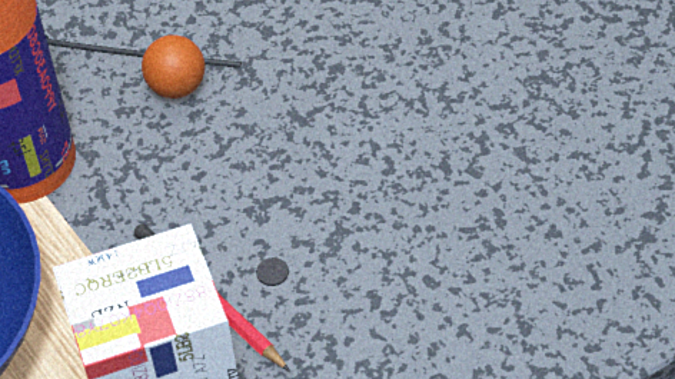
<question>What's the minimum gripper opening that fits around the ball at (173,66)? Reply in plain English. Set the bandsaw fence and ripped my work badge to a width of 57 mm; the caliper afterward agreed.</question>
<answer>Measured across, the ball at (173,66) comes to 39 mm.</answer>
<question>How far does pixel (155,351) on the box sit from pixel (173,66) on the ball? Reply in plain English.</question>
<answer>As the crow flies, pixel (173,66) on the ball to pixel (155,351) on the box is 267 mm.</answer>
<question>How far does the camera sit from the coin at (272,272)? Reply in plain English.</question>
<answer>The z-distance from the camera to the coin at (272,272) is 936 mm.</answer>
